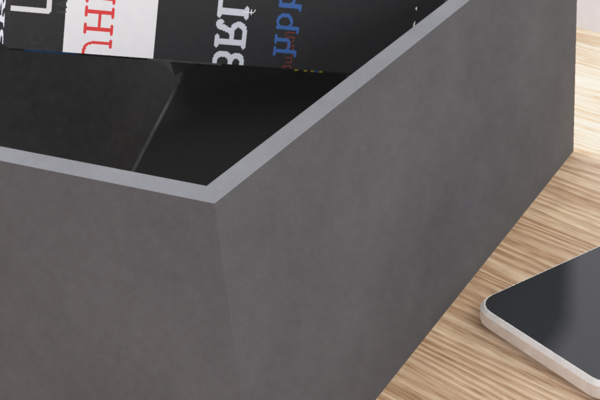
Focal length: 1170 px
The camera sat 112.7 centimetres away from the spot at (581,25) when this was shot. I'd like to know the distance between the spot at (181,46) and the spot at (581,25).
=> 74.7 centimetres.
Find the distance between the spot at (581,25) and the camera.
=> 112.7 centimetres.
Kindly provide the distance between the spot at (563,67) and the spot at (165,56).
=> 20.7 centimetres.
